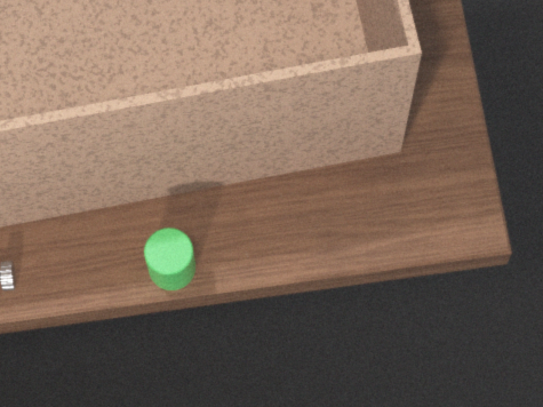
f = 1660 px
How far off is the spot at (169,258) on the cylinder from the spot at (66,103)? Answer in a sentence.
In the real scene, the spot at (169,258) on the cylinder and the spot at (66,103) are separated by 147 millimetres, point to point.

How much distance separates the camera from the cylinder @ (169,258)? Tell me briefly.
The cylinder @ (169,258) sits 1058 millimetres from the camera.

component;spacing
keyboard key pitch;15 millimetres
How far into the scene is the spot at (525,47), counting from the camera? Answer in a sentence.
The distance from the camera to the spot at (525,47) is 2053 millimetres.

